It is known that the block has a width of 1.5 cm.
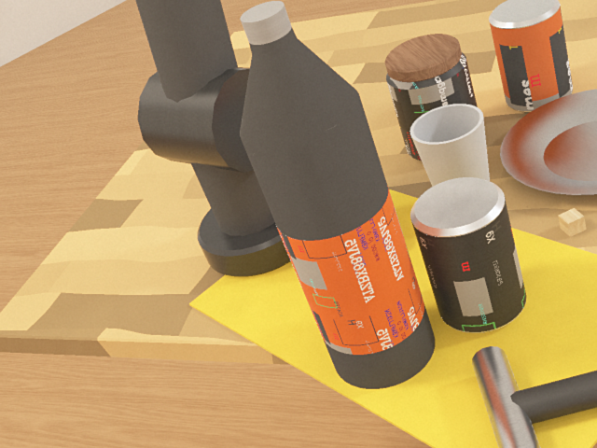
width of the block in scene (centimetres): 1.5
